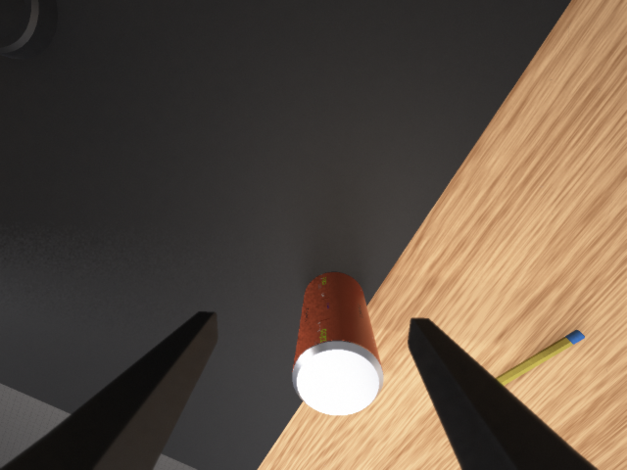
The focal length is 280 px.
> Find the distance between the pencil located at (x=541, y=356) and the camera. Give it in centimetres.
32 centimetres.
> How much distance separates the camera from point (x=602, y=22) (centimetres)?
23.2 centimetres.
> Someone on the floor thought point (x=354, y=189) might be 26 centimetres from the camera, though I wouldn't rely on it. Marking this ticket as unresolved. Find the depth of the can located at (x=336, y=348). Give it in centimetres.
19.4 centimetres.
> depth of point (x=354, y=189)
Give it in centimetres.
28.2 centimetres.
